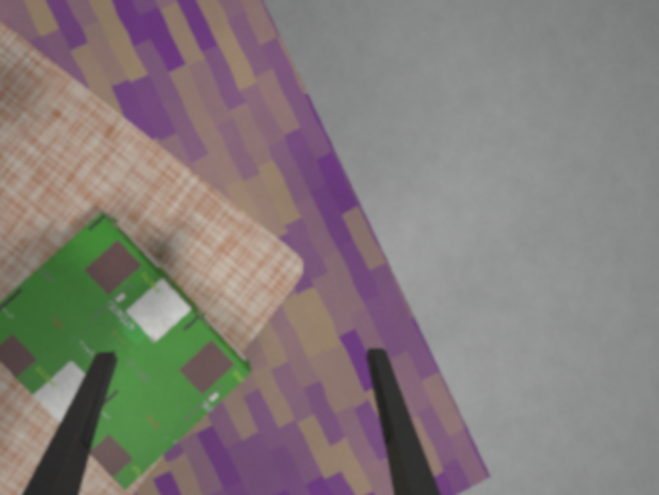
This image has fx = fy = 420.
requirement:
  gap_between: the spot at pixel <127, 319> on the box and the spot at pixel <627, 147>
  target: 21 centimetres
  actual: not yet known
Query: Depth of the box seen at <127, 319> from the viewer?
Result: approx. 26 centimetres
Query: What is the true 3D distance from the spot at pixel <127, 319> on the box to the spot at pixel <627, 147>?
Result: approx. 161 centimetres
